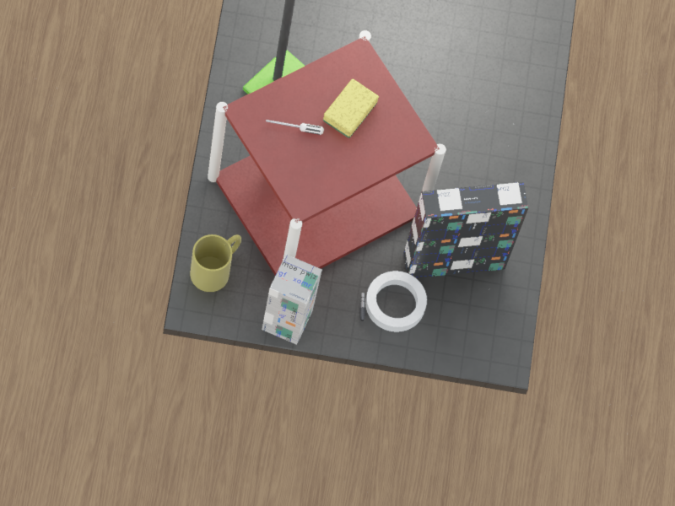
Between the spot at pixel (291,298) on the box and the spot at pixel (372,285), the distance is 0.25 meters.
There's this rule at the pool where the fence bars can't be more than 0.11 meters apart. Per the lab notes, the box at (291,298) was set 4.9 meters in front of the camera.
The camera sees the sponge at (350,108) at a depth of 4.91 meters.
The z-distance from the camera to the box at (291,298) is 4.9 meters.
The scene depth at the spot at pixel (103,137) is 6.16 meters.
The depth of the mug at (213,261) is 5.12 meters.
